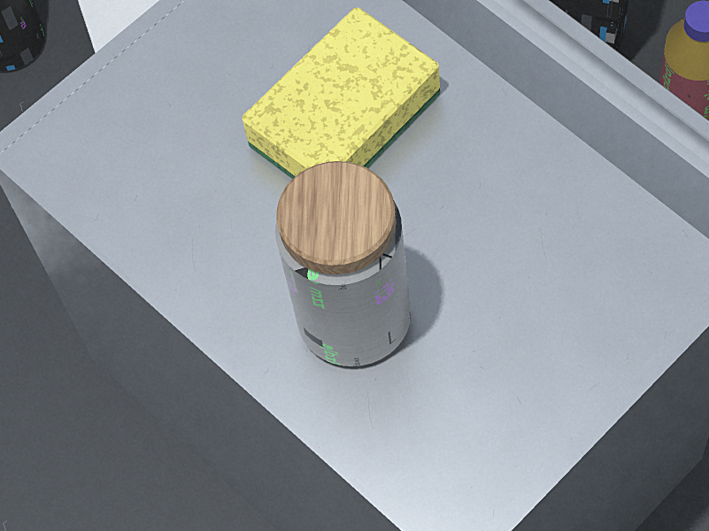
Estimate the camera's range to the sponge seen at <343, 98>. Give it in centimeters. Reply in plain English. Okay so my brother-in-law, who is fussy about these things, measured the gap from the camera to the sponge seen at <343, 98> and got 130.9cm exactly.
The sponge seen at <343, 98> sits 130.9cm from the camera.
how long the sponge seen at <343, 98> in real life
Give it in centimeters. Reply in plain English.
The span of the sponge seen at <343, 98> along its longest direction is 13.9cm.
